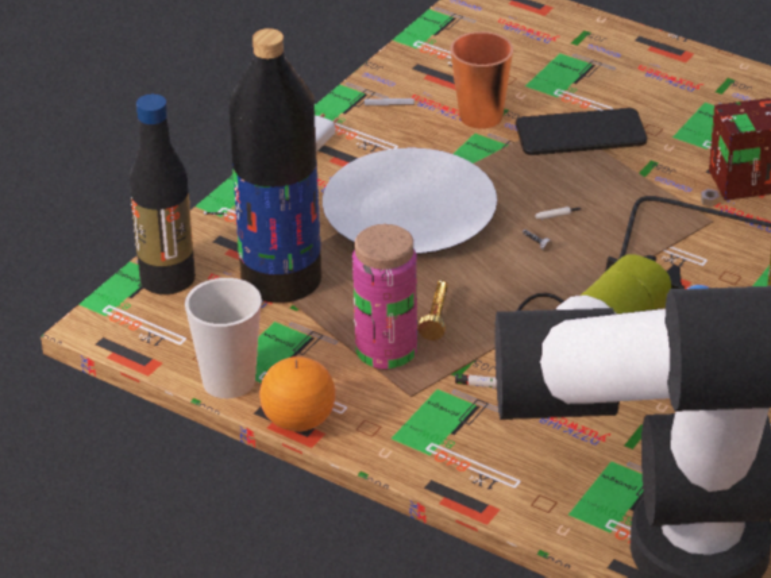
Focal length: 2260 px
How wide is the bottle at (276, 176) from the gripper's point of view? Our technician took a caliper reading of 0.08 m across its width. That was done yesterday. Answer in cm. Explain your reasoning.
Actual span = 8.0 cm (given)
No estimate is needed, so the answer is 8.0 cm.
